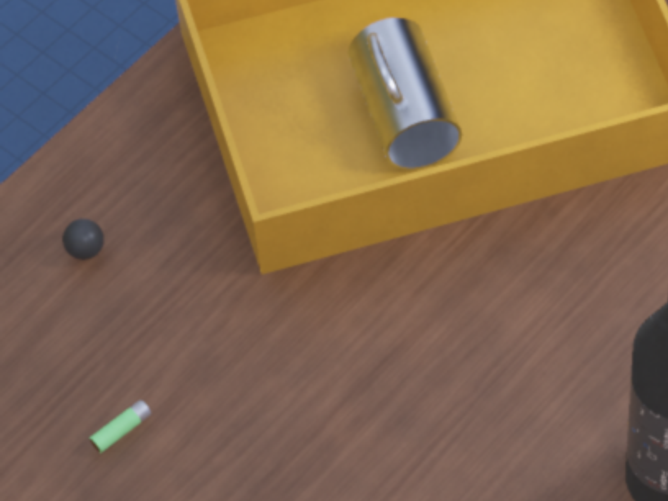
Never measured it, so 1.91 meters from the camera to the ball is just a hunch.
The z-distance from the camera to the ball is 2.17 meters.
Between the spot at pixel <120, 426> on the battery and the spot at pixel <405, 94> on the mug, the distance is 0.36 meters.
